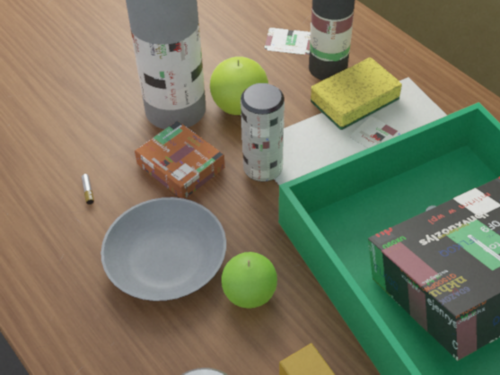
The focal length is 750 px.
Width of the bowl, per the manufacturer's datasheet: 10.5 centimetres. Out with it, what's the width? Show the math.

True size ≈ 10.5 cm (given)
Answer: 10.5 cm
